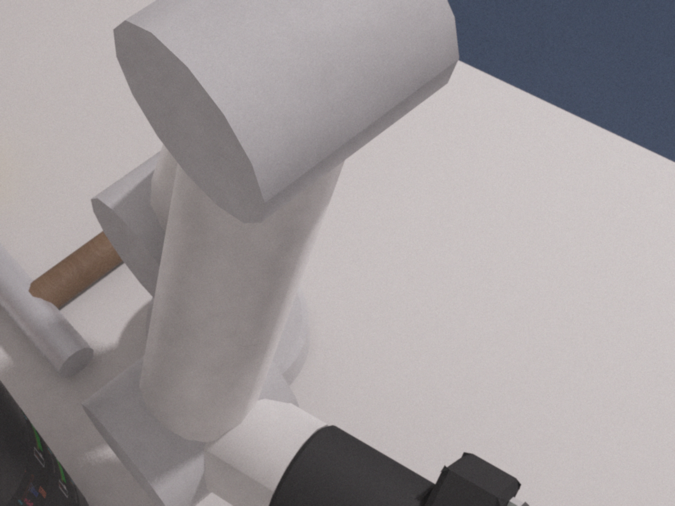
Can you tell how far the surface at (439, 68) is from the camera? 14.9 inches
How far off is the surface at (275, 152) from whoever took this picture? 13.6 inches
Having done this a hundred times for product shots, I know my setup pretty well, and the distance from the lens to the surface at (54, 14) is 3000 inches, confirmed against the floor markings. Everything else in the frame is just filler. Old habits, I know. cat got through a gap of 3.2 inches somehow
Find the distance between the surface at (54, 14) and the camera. Roughly 35 inches. The 3000 inches figure must have the wrong number or unit.
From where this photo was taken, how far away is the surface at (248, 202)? 14.5 inches
